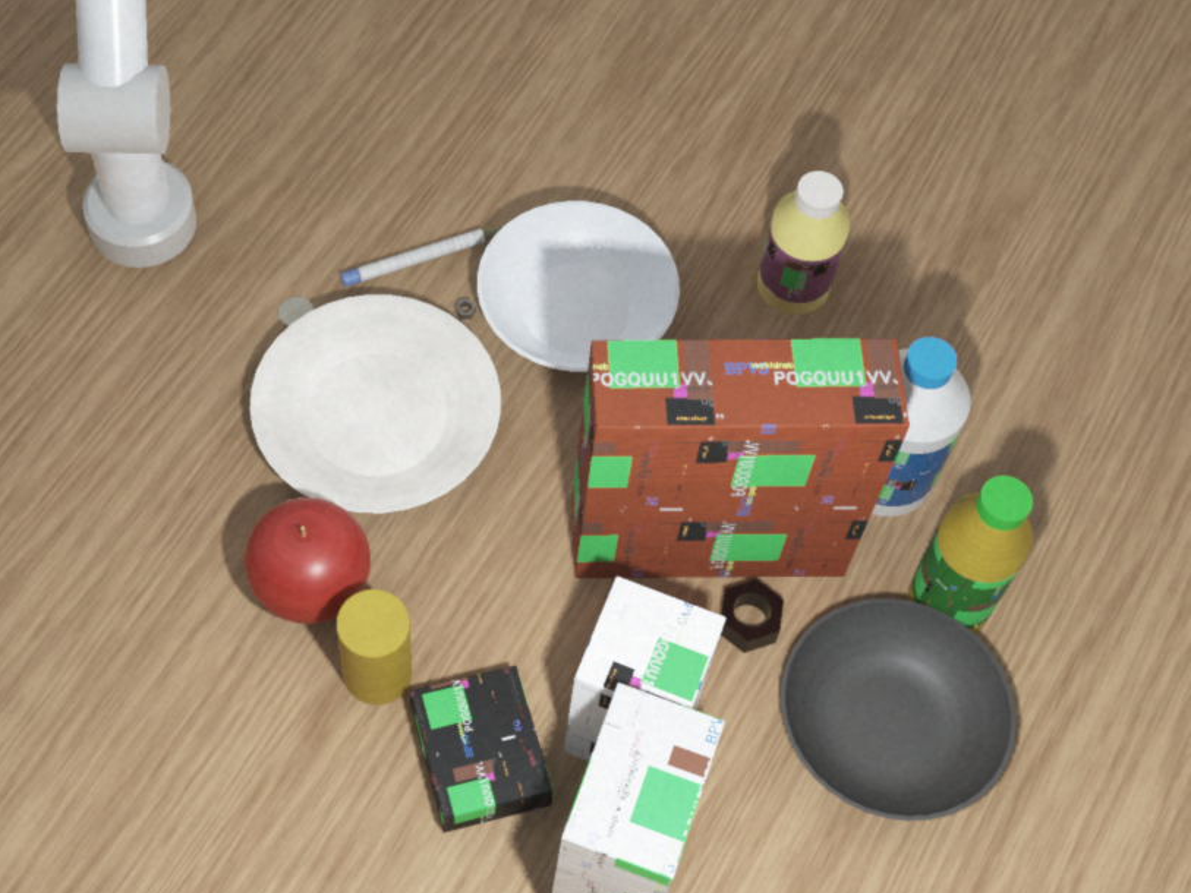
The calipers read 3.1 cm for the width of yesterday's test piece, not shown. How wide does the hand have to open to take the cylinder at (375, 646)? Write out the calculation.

Depth ≈ 115.6 cm
Edges: (339, 649), (411, 645)
Span in pixels = √((411 − 339)² + (649 − 645)²) = 72 px
Focal length ≈ 1910 px
Real span = depth × span in pixels ÷ focal length = 115.6 × 72 ÷ 1910 = 4.4 cm
